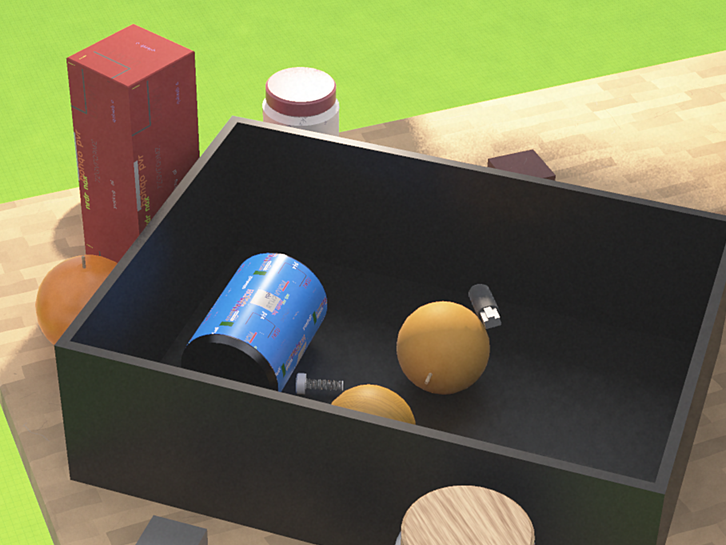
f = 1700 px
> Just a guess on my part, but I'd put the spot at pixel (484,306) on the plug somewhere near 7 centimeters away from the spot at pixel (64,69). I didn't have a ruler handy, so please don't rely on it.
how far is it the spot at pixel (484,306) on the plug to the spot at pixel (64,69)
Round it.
215 centimeters.
